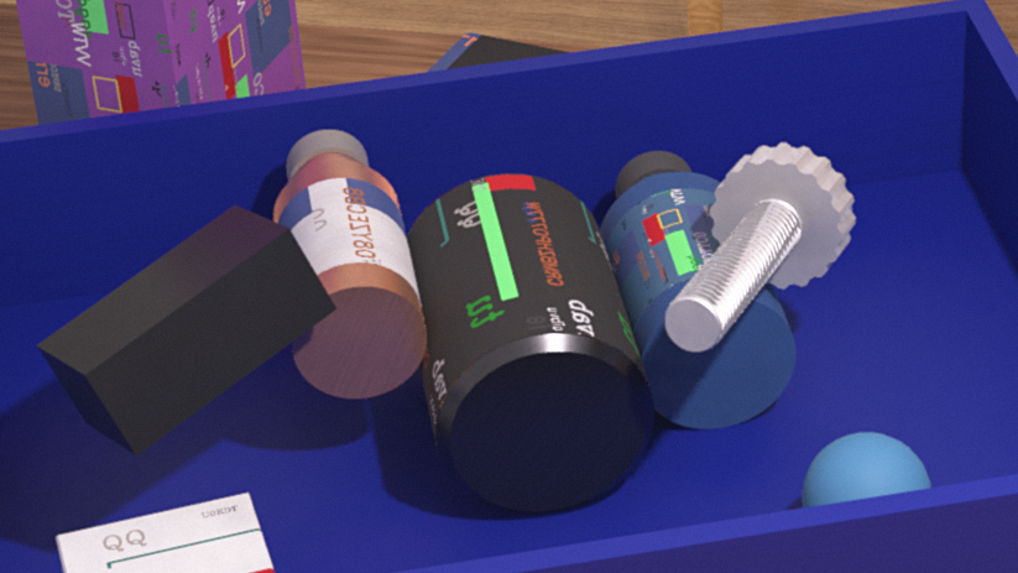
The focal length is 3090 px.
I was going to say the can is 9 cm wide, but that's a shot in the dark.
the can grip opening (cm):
7
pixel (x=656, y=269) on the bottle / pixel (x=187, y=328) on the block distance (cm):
18
